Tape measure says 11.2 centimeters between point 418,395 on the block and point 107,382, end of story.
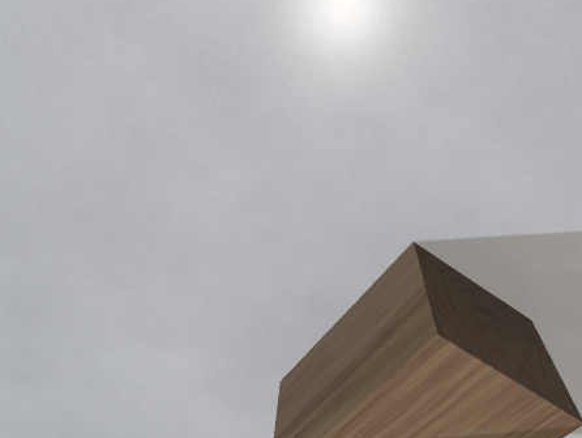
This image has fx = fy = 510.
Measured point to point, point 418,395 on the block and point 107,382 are 11.2 centimeters apart.
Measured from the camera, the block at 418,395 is 11.6 centimeters away.
